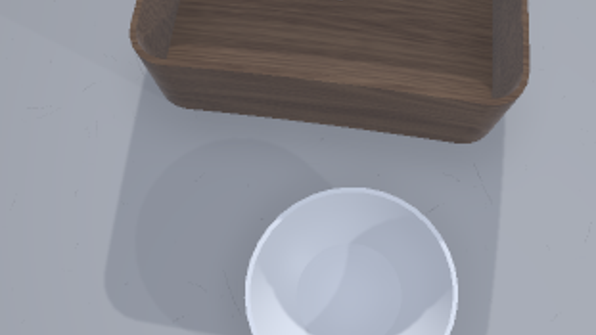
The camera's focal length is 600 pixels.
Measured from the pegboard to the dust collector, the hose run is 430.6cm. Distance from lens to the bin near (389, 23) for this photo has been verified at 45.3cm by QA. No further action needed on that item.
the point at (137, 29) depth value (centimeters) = 37.5
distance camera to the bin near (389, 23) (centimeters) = 45.3
